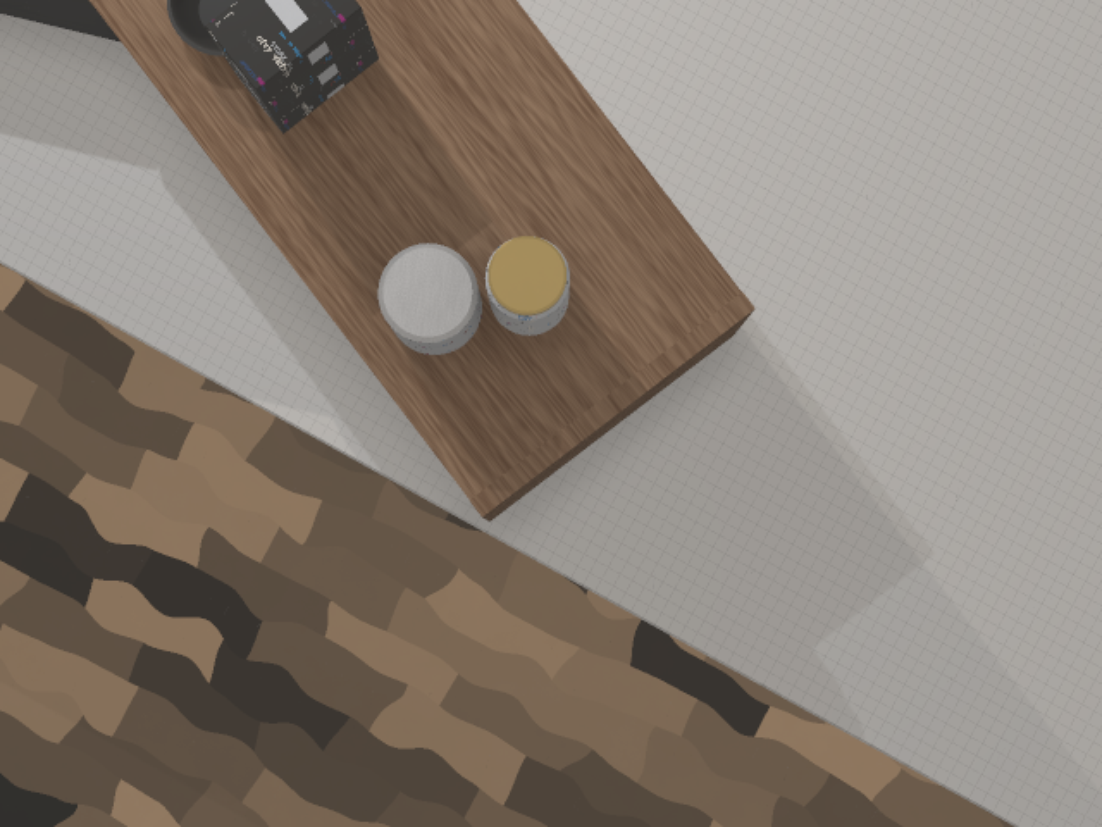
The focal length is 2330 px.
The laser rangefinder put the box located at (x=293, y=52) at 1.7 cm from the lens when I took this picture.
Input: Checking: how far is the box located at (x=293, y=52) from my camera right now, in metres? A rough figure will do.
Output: Roughly 1.7 metres. The 1.7 cm figure must have the wrong number or unit.
